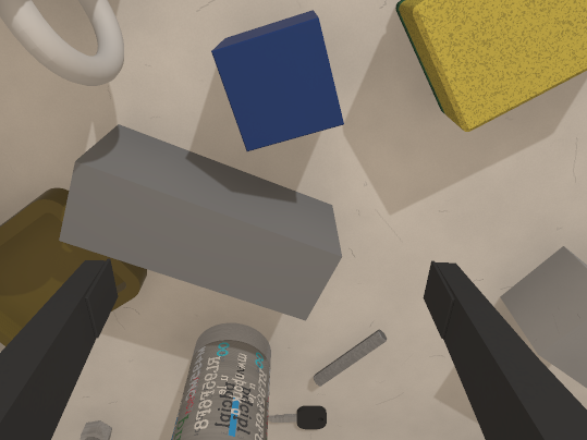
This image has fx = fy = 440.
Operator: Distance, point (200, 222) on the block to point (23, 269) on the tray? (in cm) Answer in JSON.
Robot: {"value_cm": 14.1}
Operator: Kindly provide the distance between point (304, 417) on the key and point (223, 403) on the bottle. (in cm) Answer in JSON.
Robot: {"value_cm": 11.3}
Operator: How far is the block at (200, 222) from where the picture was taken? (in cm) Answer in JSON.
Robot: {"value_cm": 18.8}
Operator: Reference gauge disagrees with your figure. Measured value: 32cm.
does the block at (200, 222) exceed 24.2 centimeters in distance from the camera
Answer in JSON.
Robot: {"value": true}
